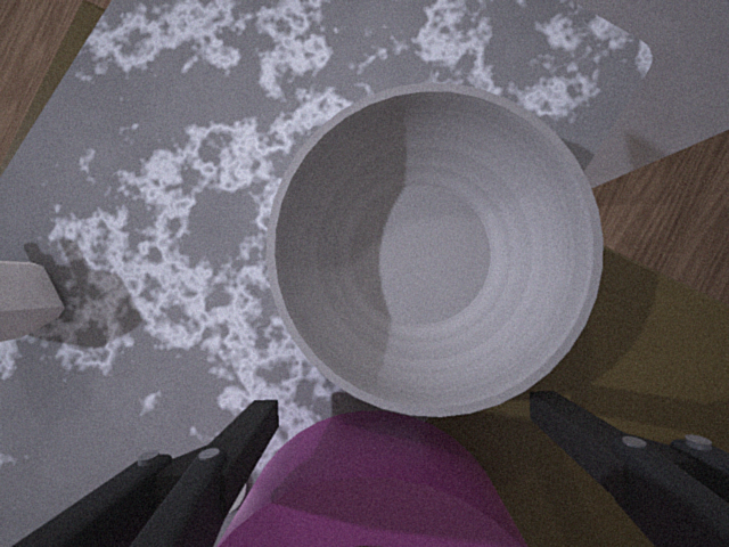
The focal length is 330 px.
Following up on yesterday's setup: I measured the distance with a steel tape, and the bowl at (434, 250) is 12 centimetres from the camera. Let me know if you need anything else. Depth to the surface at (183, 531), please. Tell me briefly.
The range from the camera to the surface at (183, 531) is 5.1 centimetres.
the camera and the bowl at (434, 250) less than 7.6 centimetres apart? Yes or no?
no
